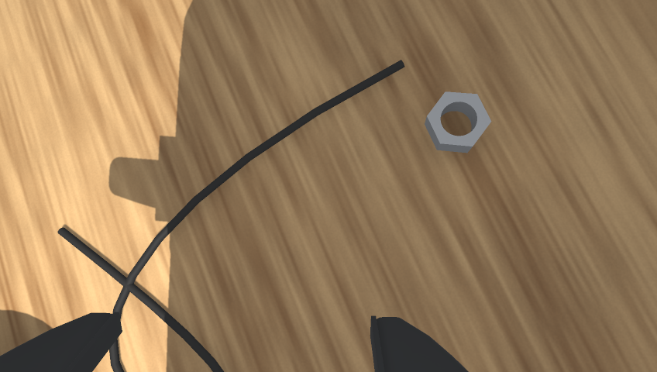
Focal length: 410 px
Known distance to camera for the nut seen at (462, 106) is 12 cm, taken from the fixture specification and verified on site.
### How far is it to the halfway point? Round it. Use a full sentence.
That comes to 6 cm.

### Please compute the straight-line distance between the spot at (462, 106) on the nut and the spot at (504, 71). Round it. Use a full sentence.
Measured in 3D, the distance from the spot at (462, 106) on the nut to the spot at (504, 71) is 2 cm.

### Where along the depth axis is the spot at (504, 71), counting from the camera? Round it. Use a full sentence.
The distance from the camera to the spot at (504, 71) is 12 cm.

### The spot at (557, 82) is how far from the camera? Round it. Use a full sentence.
The range from the camera to the spot at (557, 82) is 12 cm.

